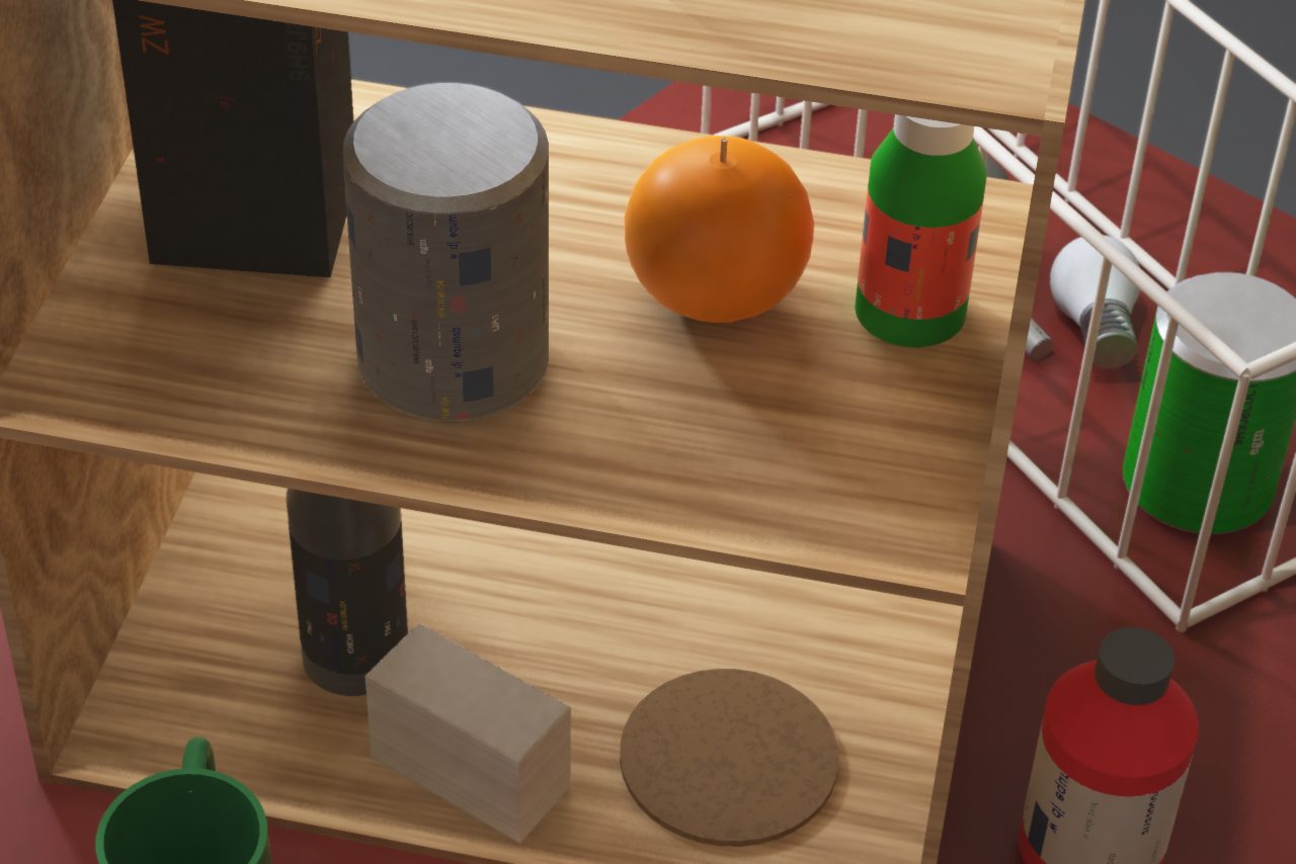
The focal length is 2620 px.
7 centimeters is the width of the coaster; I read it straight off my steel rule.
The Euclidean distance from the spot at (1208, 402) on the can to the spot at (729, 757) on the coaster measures 20 centimeters.
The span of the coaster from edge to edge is 7 centimeters.
